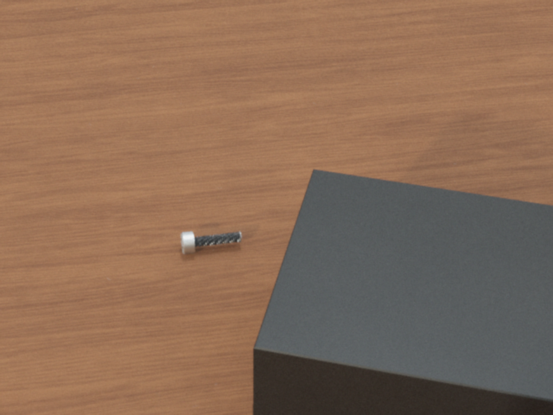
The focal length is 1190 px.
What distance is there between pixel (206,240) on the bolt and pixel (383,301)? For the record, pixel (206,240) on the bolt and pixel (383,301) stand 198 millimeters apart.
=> 198 millimeters
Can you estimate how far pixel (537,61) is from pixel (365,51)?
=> 146 millimeters
